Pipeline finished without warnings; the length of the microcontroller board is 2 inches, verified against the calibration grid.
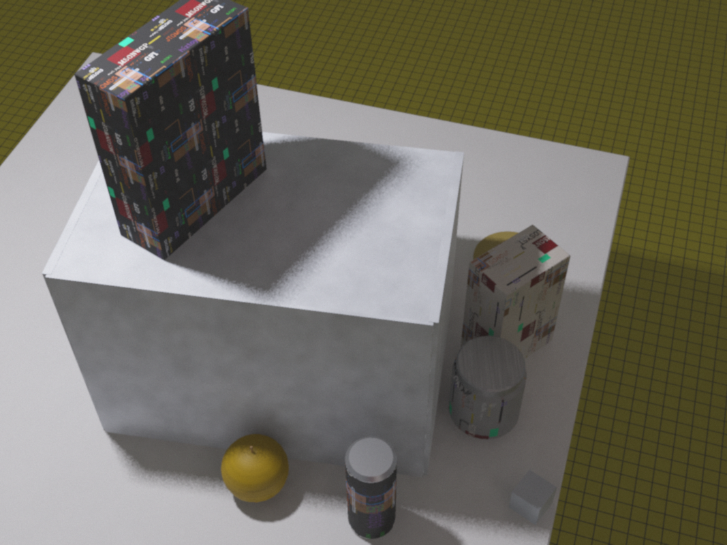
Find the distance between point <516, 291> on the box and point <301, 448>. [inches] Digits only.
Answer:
12
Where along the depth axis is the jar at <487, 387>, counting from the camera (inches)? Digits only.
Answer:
43.1
